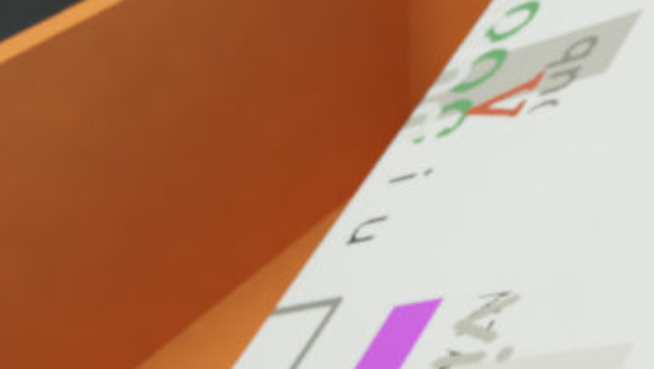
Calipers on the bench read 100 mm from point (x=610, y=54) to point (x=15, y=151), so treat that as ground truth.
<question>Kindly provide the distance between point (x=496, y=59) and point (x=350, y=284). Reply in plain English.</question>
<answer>It comes to 52 mm.</answer>
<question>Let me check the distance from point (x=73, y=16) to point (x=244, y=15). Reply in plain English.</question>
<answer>It comes to 45 mm.</answer>
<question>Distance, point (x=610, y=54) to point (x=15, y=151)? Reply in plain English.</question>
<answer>100 mm, as you mentioned.</answer>
